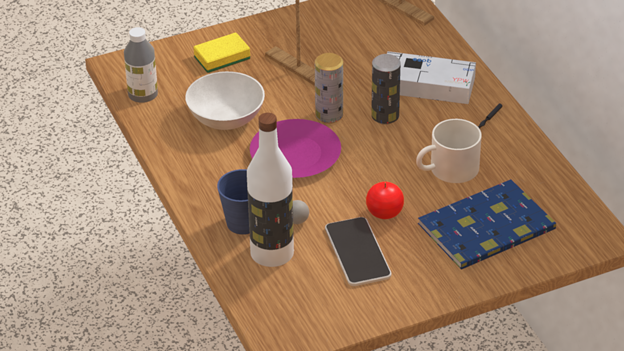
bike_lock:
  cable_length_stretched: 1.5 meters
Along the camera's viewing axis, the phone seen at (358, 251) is 3.1 meters out.
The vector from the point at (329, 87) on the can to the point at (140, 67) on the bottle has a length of 0.4 meters.
